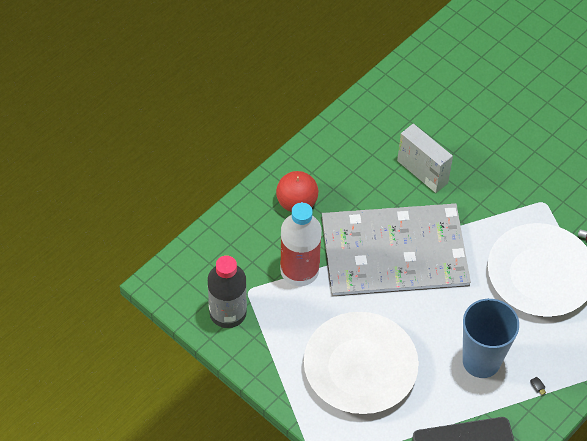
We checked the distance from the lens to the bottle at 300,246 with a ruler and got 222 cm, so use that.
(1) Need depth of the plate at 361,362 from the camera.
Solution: 224 cm
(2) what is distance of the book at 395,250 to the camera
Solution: 234 cm
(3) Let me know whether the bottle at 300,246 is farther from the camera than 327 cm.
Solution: no
